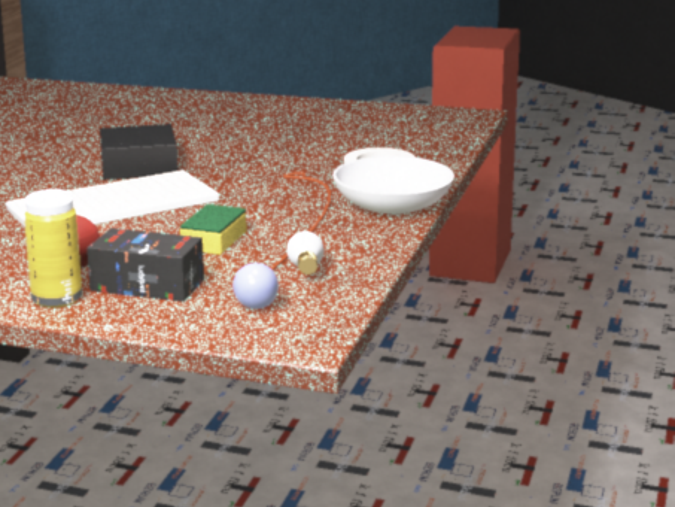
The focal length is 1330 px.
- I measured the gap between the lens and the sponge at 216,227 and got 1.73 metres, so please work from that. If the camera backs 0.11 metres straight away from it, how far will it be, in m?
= 1.84
